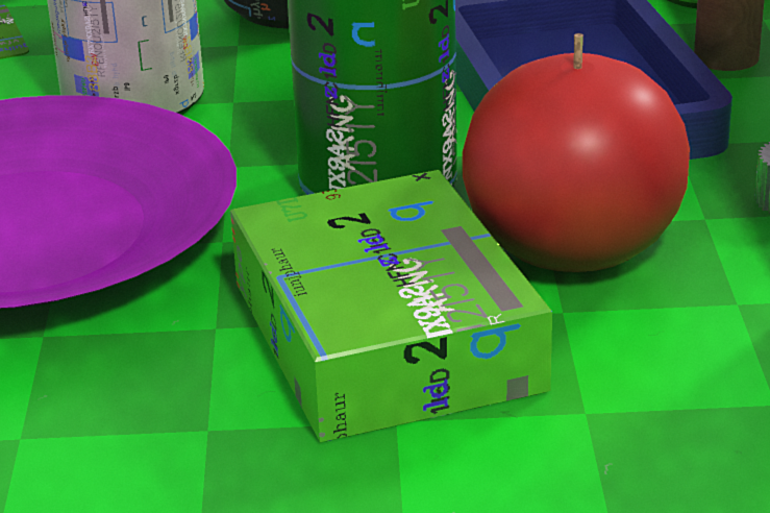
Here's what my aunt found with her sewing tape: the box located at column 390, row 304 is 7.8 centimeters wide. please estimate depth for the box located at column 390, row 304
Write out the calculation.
True span = 7.8 cm (from the question)
Edges: (261, 329), (519, 271)
Span in the image = sqrt((519 - 261)^2 + (329 - 271)^2) = 264 px
Focal length ≈ 1800 px
Depth = focal length * true span / span in the image = 1800 * 7.8 / 264 = 53.2 cm
